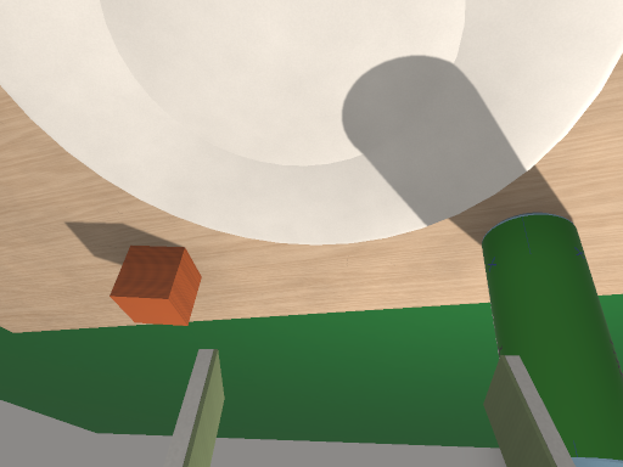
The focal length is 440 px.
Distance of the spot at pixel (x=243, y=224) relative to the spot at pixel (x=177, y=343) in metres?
around 2.544 m
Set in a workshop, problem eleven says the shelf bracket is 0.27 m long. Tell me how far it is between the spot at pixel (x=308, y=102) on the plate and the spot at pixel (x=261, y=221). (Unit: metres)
around 0.084 m
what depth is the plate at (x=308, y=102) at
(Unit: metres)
around 0.202 m
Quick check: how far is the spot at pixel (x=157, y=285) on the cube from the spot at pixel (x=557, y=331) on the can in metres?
around 0.243 m
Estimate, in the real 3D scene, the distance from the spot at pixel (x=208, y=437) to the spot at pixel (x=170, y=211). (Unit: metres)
around 0.175 m
